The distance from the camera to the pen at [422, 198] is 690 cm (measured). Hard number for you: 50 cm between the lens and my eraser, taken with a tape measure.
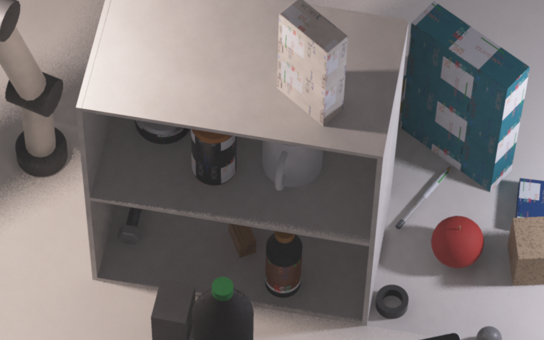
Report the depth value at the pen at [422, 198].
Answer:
690 cm
